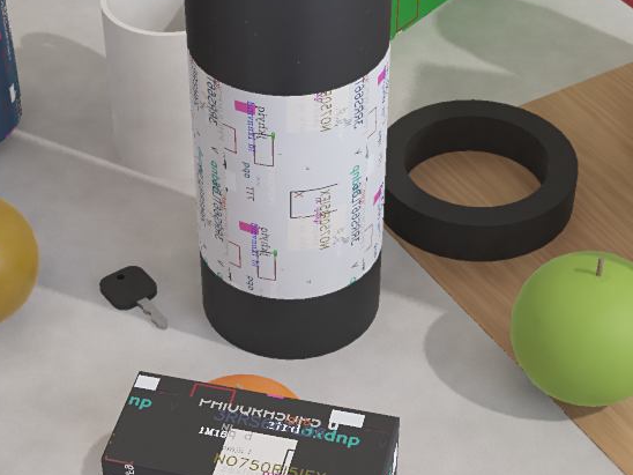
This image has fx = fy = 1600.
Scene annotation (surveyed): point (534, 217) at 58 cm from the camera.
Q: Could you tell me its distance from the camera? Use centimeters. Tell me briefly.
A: The distance between the lens and point (534, 217) is 58cm.
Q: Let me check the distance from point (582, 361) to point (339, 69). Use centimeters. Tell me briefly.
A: From point (582, 361) to point (339, 69) it is 12.1cm.
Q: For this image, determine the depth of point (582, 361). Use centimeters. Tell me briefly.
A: The z-distance from the camera to point (582, 361) is 50.4cm.
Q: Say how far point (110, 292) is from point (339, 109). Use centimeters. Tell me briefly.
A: A straight line from point (110, 292) to point (339, 109) would be 13.3cm long.
